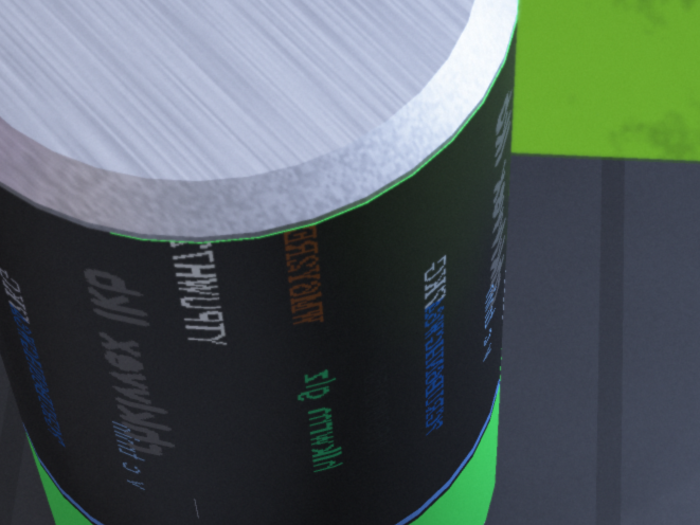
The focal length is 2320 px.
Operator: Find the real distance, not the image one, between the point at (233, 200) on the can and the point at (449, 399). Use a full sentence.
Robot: The direct distance between the point at (233, 200) on the can and the point at (449, 399) works out to 6.4 cm.
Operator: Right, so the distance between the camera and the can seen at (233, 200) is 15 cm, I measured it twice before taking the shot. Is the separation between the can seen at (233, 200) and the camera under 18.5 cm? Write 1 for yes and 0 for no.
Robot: 1
